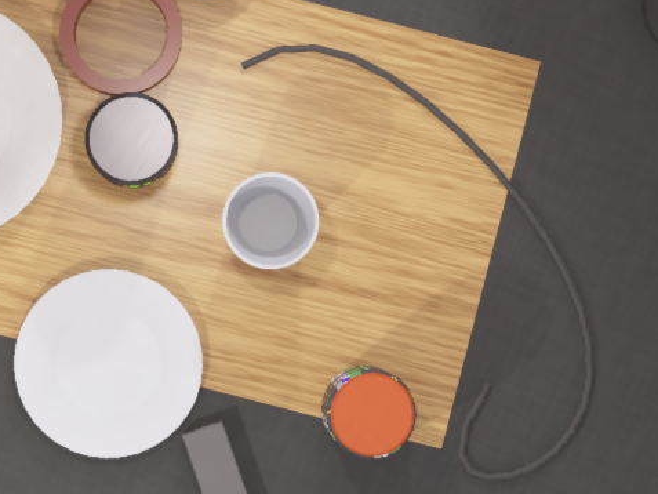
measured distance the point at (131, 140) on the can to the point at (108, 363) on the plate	0.2 meters
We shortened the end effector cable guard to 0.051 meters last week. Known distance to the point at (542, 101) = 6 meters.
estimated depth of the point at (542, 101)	6 meters
